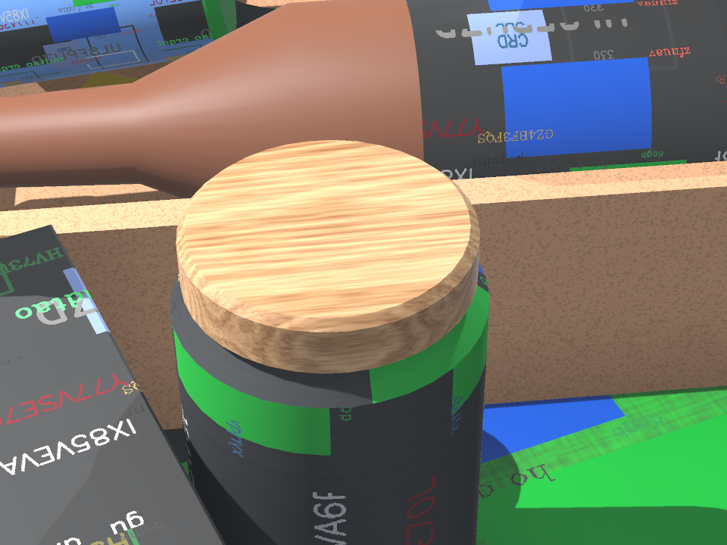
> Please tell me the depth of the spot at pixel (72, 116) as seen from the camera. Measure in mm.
499 millimeters
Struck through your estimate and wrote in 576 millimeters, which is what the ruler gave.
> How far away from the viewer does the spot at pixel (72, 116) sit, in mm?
576 millimeters
